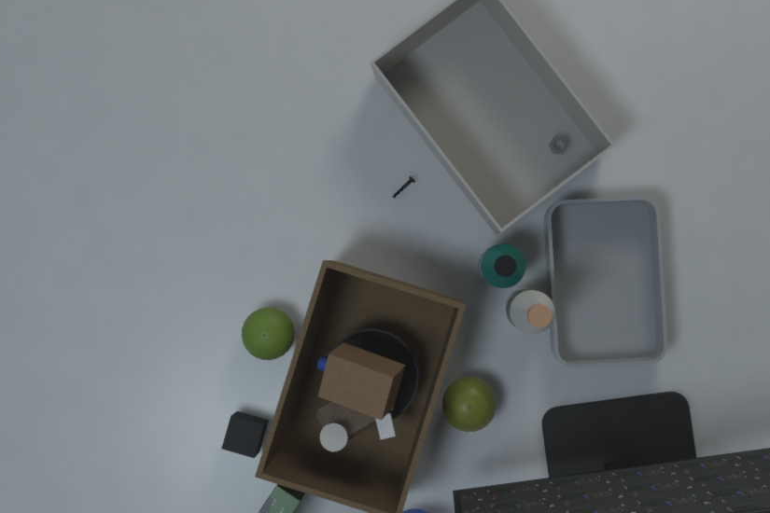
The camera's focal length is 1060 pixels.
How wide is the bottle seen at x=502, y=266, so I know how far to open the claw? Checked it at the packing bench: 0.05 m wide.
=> 0.05 m
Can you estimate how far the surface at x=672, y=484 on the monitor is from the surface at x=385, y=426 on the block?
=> 0.3 m
